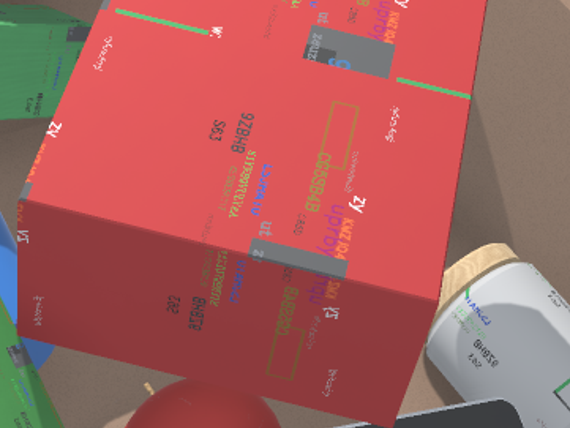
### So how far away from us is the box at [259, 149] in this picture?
571 mm

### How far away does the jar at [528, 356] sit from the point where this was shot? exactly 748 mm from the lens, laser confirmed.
748 mm

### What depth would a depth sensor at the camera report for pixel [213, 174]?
560 mm

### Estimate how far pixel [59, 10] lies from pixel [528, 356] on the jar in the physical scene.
302 mm

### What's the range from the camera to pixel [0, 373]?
593 mm

